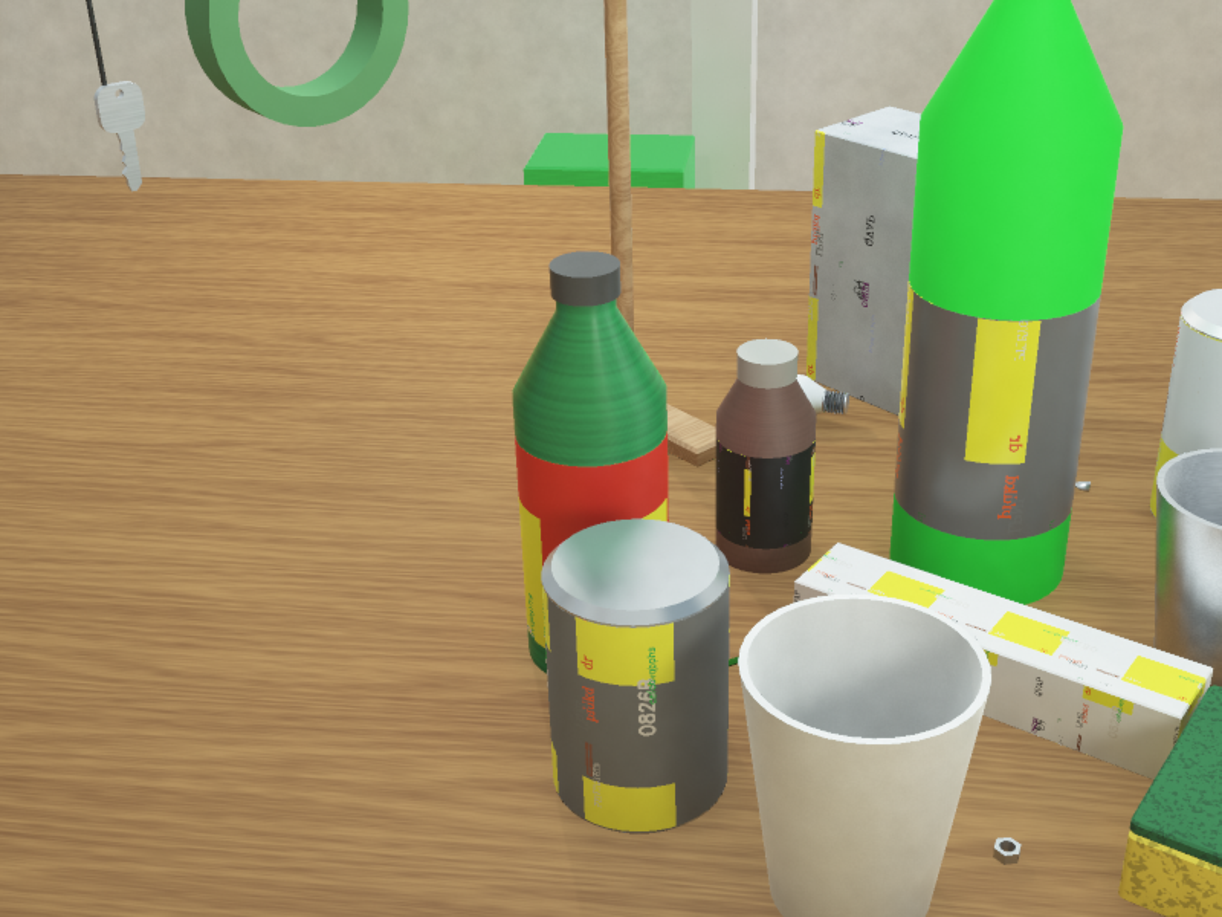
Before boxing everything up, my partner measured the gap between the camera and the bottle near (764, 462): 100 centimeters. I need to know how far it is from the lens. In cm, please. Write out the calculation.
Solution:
Distance ≈ 100.0 cm (your figure)
There's nothing to calculate: the depth is 100.0 cm.
